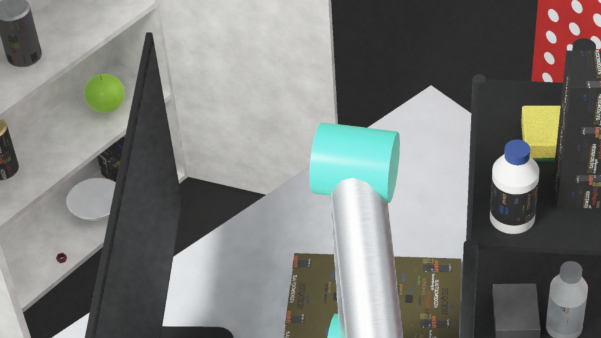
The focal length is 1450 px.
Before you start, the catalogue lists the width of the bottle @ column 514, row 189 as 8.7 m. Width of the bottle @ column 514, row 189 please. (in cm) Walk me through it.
8.7 m can't be right, so I'll go by the picture.
Depth ≈ 172.0 cm
Opposite edges: (491, 184), (537, 188)
Size in pixels = sqrt((537 - 491)^2 + (188 - 184)^2) = 46 px
Actual size = depth * size in pixels / focal length = 172.0 * 46 / 1450 = 5.5 cm
